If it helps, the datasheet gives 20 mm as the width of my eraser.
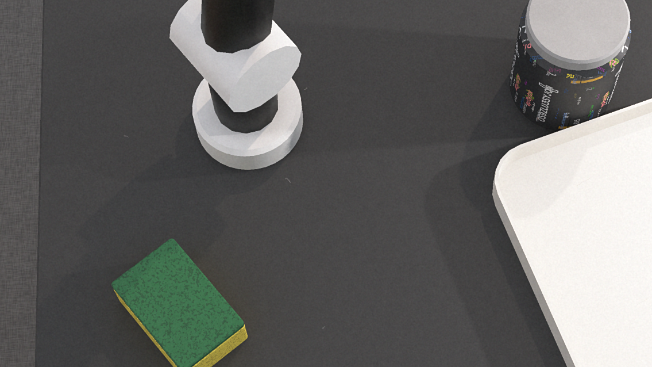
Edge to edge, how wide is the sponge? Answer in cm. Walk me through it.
Distance from the camera ≈ 110.7 cm
Edge pixels: (148, 336), (211, 283)
Span in pixels = √((211 − 148)² + (336 − 283)²) = 82 px
Focal length ≈ 1410 px
Physical span = distance from the camera × span in pixels / focal length = 110.7 × 82 / 1410 = 6.4 cm
